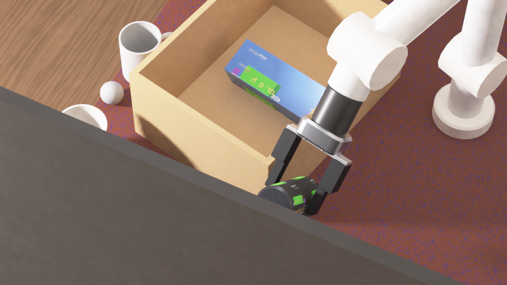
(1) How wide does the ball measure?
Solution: 0.04 metres.
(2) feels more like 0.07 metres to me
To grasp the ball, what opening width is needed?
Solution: 0.04 metres.
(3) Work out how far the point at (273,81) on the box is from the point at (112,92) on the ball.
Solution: 0.29 metres.
